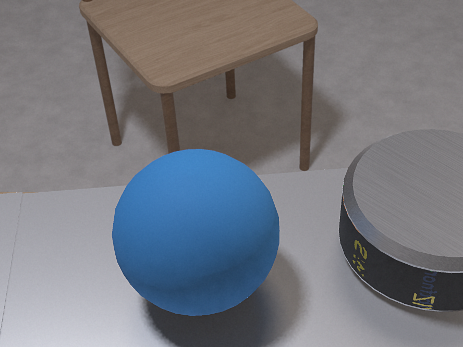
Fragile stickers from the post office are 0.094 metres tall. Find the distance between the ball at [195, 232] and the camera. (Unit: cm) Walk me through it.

Actual span: about 6.4 cm
Edge pixels: (121, 195), (270, 269)
Span in the image = sqrt((270 - 121)^2 + (269 - 195)^2) = 166 px
Focal length: about 760 px
Depth = focal length * actual span / span in the image = 760 * 6.4 / 166 = 29.3 cm
